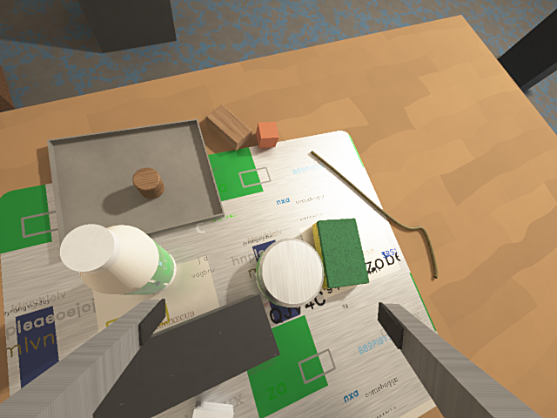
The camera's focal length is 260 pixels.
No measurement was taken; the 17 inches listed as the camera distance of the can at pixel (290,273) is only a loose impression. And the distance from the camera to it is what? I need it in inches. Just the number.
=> 12.7
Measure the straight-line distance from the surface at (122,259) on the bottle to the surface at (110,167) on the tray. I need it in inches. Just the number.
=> 8.6
